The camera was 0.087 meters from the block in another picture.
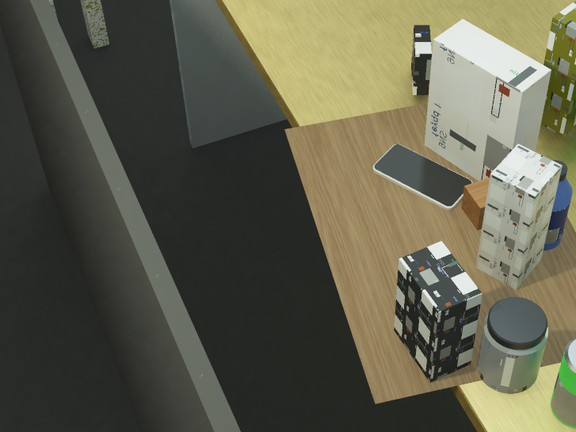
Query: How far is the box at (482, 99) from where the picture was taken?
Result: 1.55 meters
